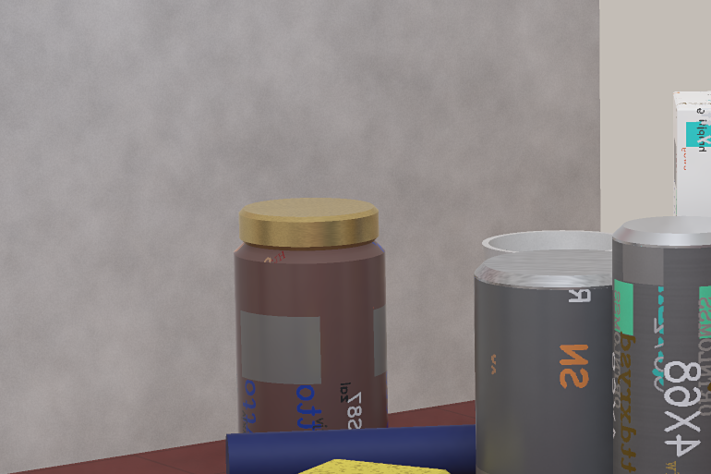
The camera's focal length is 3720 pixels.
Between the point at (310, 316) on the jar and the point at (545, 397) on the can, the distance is 0.19 metres.
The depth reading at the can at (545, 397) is 1.48 metres.
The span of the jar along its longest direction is 0.11 metres.
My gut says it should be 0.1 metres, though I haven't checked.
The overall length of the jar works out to 0.11 metres.
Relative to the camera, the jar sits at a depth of 1.63 metres.
